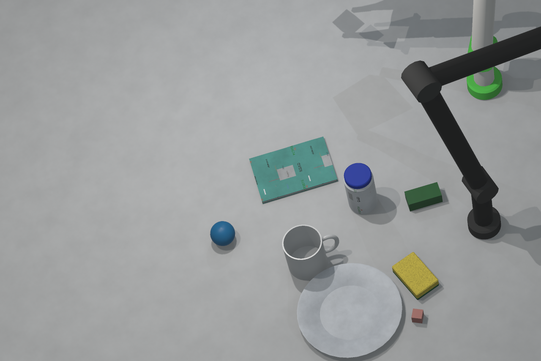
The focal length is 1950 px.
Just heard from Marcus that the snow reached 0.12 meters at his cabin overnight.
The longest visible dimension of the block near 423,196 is 0.08 meters.
